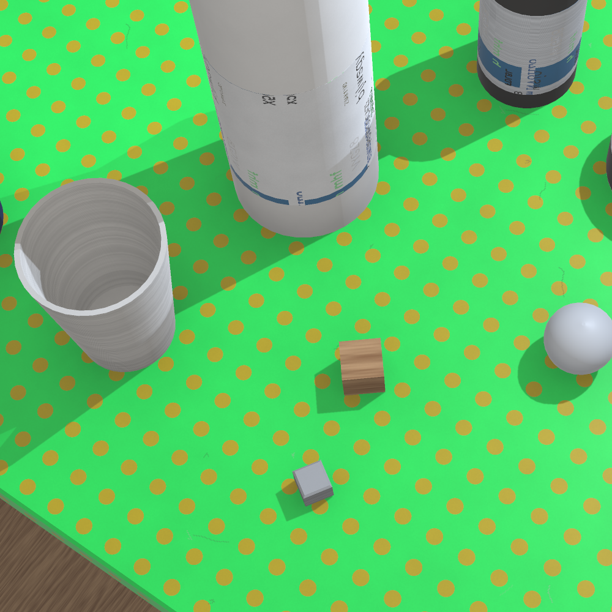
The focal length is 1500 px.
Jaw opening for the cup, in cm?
7.7
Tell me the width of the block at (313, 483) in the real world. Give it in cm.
1.7
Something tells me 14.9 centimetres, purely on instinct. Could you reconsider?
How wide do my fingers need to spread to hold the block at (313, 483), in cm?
1.7
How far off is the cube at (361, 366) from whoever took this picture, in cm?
82.5
